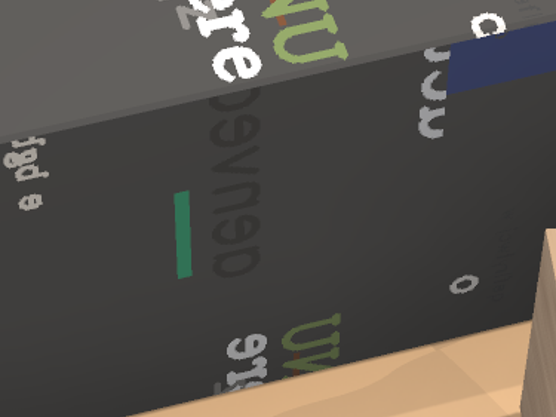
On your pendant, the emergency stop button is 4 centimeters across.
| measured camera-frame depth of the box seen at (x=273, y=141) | 43 centimeters. |
